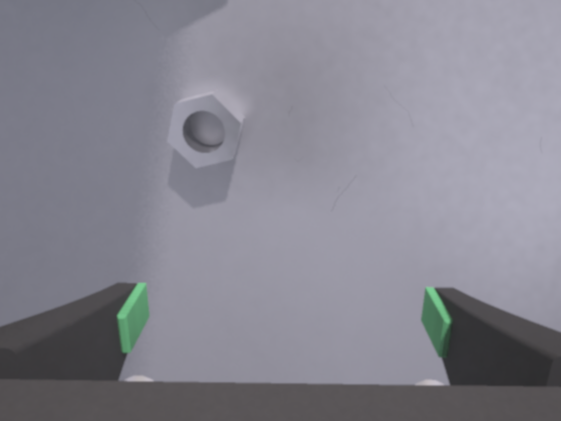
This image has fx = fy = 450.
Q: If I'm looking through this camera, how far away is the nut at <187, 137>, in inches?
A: 7
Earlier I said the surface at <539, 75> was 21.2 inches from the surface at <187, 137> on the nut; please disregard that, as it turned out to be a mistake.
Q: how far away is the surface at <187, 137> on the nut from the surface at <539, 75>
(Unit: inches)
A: 5.5
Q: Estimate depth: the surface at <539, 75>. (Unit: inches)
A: 6.8
